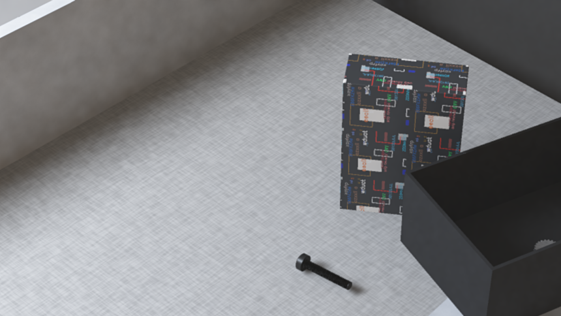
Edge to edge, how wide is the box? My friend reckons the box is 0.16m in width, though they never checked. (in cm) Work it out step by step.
Depth ≈ 179.3 cm
Endpoints: (342, 130), (461, 142)
Apparent size = √((461 - 342)² + (142 - 130)²) = 120 px
Focal length ≈ 1400 px
True size = depth · apparent size / focal length = 179.3 · 120 / 1400 = 15.4 cm
